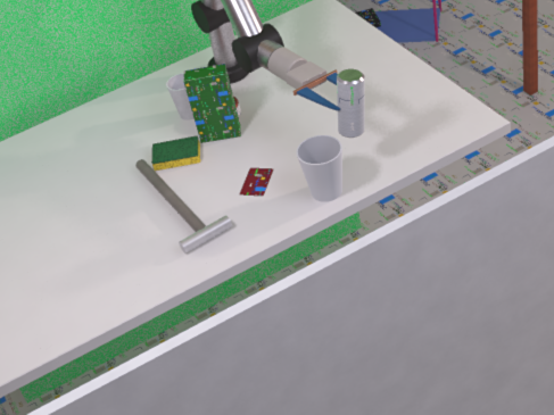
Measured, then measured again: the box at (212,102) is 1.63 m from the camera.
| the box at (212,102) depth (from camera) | 1.63 m |
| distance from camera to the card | 1.57 m |
